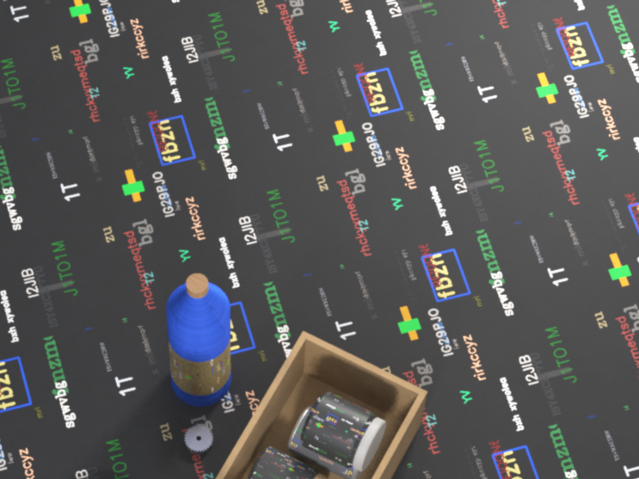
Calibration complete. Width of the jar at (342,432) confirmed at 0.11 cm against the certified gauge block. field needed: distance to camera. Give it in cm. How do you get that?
0.11 cm can't be right, so I'll go by the picture.
Physical size ≈ 10.6 cm
Edge pixels: (308, 415), (377, 448)
Size in the image = sqrt((377 - 308)^2 + (448 - 415)^2) = 76 px
Focal length ≈ 2010 px
Depth = focal length * physical size / size in the image = 2010 * 10.6 / 76 = 280.3 cm
